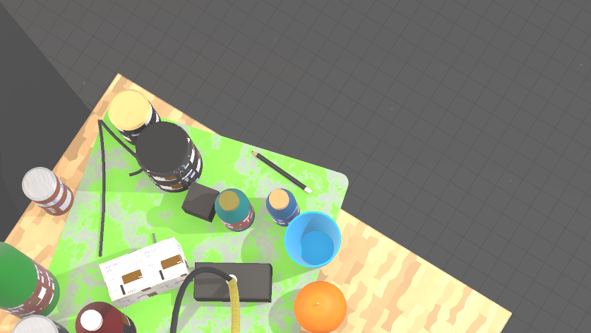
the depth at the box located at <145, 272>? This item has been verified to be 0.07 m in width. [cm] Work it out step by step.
Physical span ≈ 7.0 cm (as stated)
Edges: (137, 250), (154, 295)
Span in the image = √((154 − 137)² + (295 − 250)²) = 48 px
Focal length ≈ 1740 px
Depth = focal length × physical span ÷ span in the image = 1740 × 7.0 ÷ 48 = 253.8 cm
